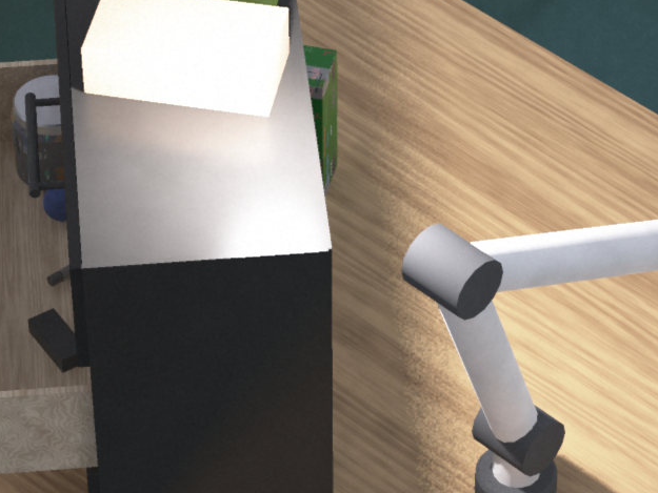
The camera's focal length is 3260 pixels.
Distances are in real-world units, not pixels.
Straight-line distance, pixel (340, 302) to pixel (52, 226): 0.34 m.
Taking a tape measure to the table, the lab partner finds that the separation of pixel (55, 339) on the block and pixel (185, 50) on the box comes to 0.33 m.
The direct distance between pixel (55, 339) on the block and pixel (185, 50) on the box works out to 0.33 m.
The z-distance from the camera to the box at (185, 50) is 2.87 m.
